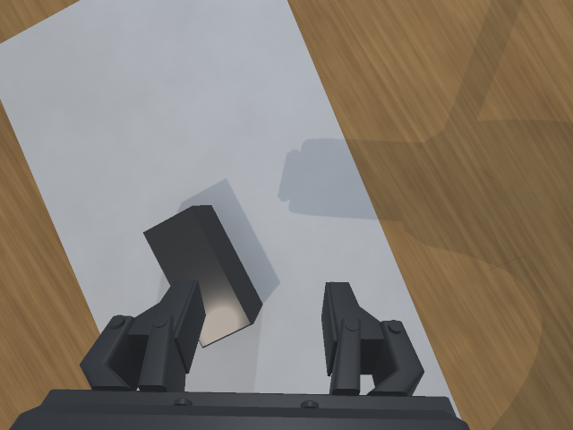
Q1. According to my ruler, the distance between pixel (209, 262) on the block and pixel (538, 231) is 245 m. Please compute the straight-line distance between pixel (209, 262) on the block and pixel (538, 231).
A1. That 245 m doesn't fit this picture. I'd estimate 245 millimetres.

